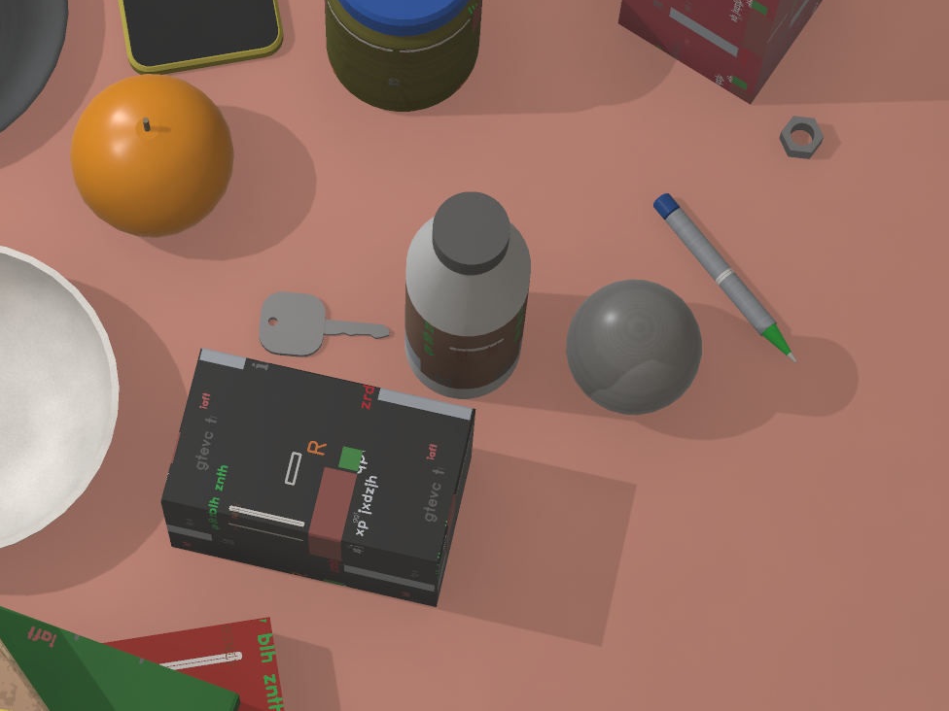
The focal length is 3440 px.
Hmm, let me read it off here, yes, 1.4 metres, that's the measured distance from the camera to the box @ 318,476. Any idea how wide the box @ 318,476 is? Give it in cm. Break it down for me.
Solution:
Depth: about 140.0 cm (as stated)
Edges: (176, 444), (459, 508)
Apparent span = sqrt((459 - 176)^2 + (508 - 444)^2) = 290 px
True span = depth * apparent span / focal length = 140.0 * 290 / 3440 = 11.8 cm
